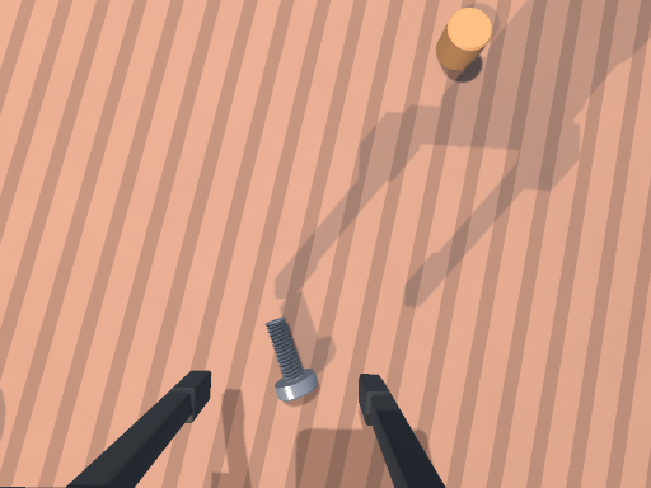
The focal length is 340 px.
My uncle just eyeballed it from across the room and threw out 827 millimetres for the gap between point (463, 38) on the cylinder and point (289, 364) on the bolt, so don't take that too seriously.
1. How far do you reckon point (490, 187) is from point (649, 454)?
179 millimetres.
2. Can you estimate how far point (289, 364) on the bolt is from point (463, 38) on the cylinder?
206 millimetres.
